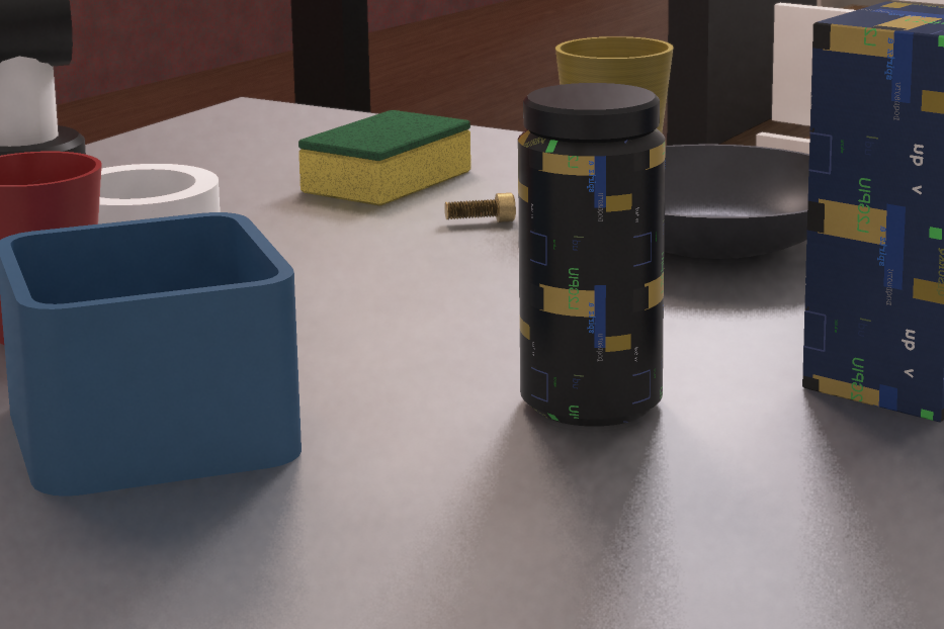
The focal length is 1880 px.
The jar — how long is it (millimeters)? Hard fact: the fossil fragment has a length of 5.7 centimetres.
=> 158 millimetres
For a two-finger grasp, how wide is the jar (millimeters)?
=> 65 millimetres
